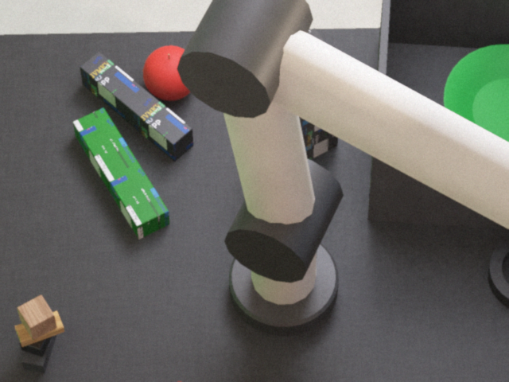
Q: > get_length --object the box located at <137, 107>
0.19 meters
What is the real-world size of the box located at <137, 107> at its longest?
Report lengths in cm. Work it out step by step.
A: Actual span ≈ 19.0 cm (your figure)
No estimate is needed, so the answer is 19.0 cm.
